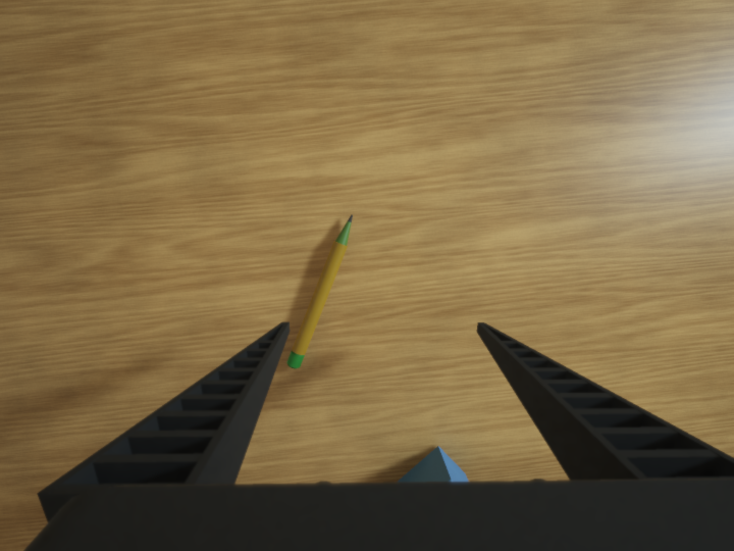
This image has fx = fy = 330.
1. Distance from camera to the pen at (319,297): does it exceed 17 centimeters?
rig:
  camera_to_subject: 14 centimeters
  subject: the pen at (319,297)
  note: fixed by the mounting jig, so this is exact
No
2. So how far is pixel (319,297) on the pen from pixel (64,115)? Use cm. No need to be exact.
About 13 centimeters
